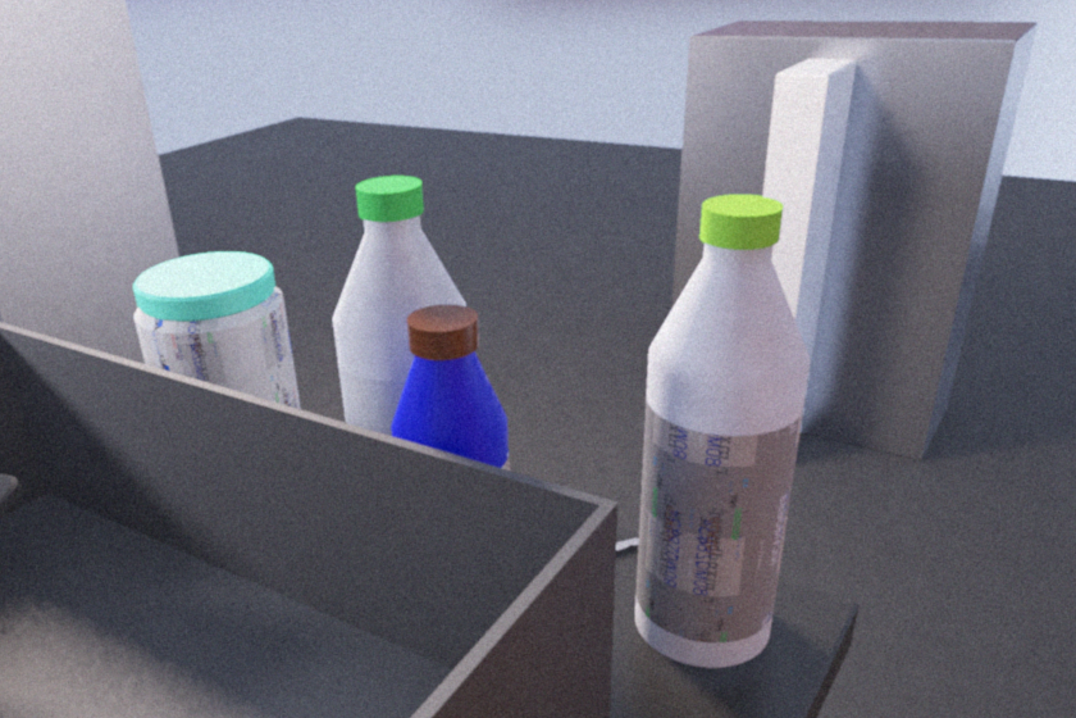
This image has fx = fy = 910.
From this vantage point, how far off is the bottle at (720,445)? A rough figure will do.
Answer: About 15 inches.
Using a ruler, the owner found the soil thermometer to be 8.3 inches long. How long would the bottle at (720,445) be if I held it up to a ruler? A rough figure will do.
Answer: It measures roughly 8 inches.
